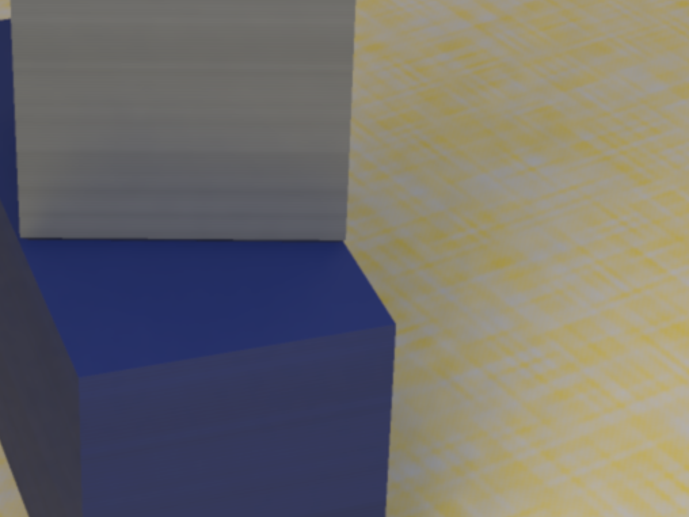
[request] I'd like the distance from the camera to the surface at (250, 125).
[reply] That's 36.7 centimetres.
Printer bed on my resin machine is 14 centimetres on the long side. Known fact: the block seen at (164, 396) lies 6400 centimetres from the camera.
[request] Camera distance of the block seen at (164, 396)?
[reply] Roughly 35.6 centimetres. The 6400 centimetres figure must have the wrong number or unit.
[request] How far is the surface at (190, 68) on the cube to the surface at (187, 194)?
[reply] approx 2.1 centimetres
